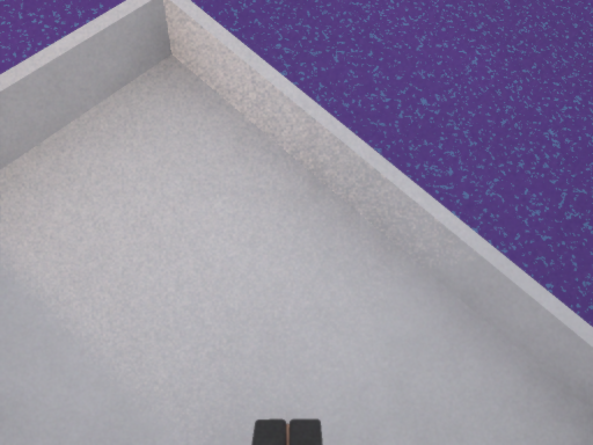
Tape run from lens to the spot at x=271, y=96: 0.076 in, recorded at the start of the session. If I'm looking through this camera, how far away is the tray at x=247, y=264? 7.3 in.
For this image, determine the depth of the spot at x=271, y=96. About 7.3 in, going by the photo. Is 0.076 in a typo?
